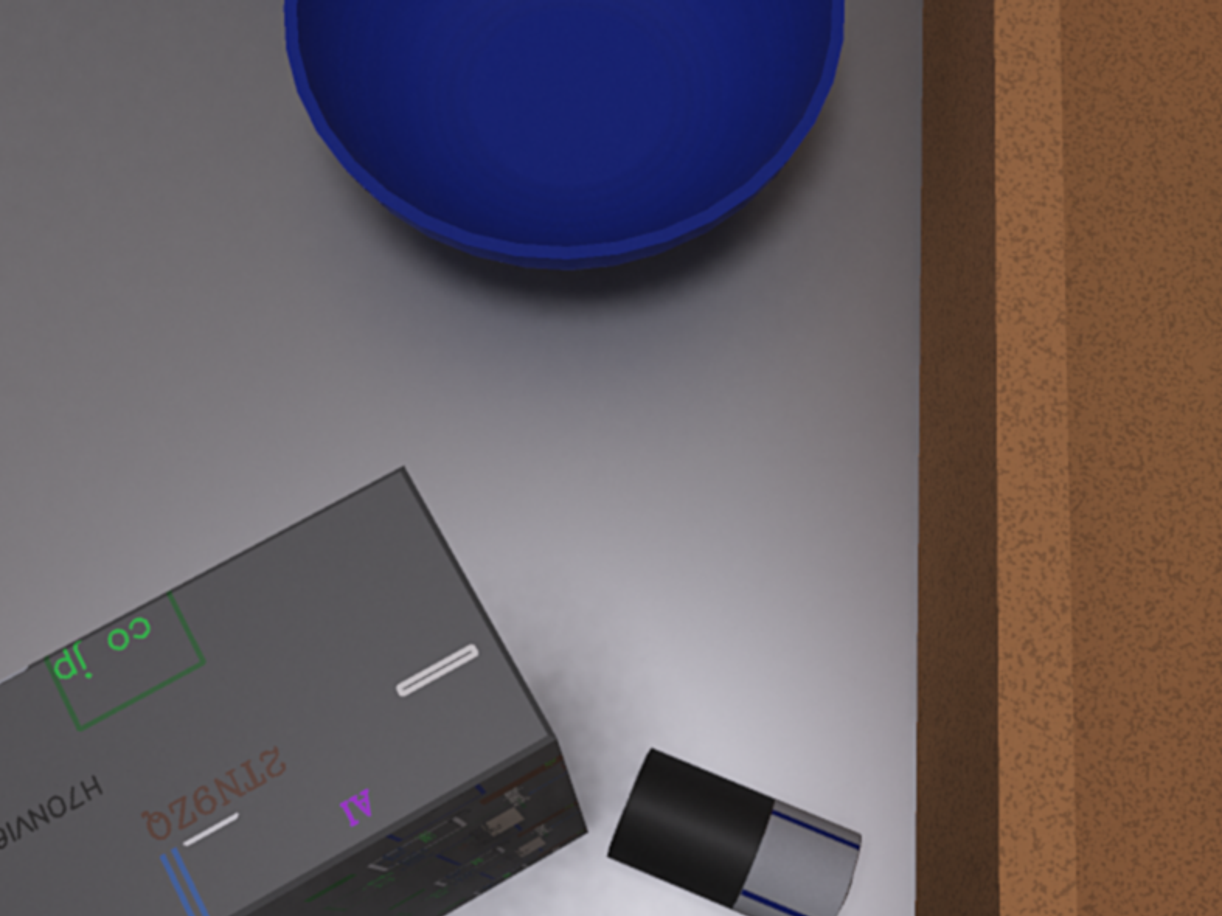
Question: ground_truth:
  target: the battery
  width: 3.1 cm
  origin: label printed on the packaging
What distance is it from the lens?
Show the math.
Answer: Actual size: about 3.1 cm (your figure)
Opposite edges: (714, 901), (760, 792)
Size in the image = sqrt((760 - 714)^2 + (901 - 792)^2) = 118 px
Focal length: about 1440 px
Distance = focal length * actual size / size in the image = 1440 * 3.1 / 118 = 37.8 cm
